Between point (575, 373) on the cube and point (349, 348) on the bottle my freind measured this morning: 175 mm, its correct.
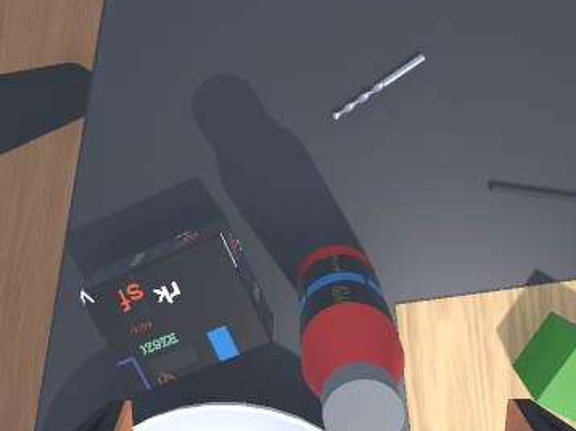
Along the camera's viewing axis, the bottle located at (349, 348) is 316 mm out.
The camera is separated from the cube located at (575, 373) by 412 mm.
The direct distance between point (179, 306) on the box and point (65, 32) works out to 977 mm.
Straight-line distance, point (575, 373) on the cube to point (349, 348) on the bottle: 175 mm.
